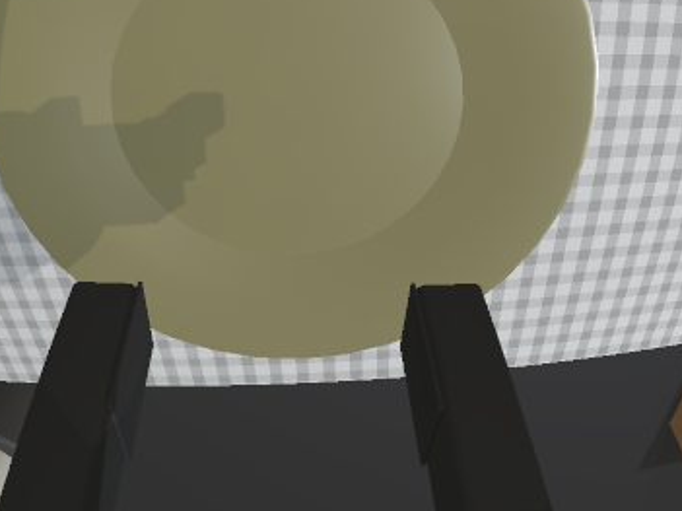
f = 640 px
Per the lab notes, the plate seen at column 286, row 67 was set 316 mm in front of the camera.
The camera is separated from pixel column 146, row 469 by 2130 mm.
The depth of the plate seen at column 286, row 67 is 316 mm.
